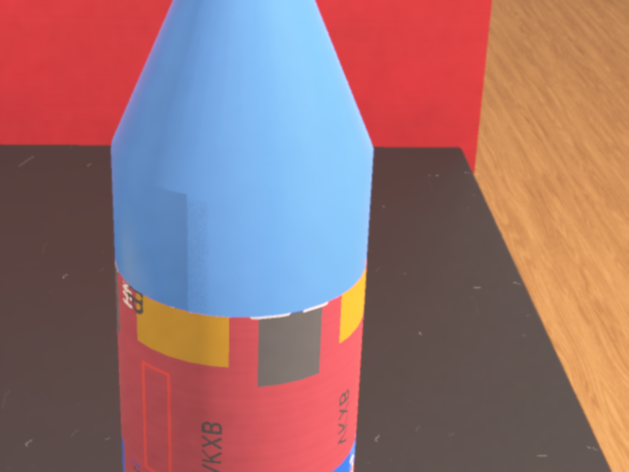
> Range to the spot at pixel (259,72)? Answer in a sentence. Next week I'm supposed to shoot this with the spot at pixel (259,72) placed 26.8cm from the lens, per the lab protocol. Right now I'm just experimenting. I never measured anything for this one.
It's roughly 33cm from the lens.
